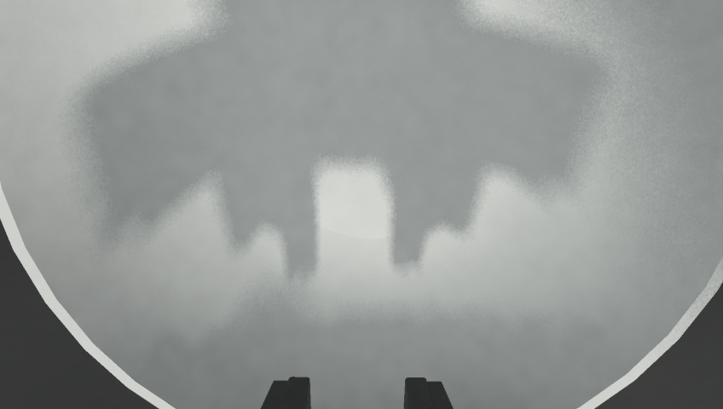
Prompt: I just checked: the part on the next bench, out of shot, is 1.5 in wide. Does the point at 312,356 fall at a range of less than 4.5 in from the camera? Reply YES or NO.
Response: NO.

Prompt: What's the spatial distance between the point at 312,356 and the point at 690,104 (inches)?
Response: 4.7

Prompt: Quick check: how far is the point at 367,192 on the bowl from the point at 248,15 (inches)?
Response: 2.5

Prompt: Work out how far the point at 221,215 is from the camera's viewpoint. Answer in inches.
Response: 5.4

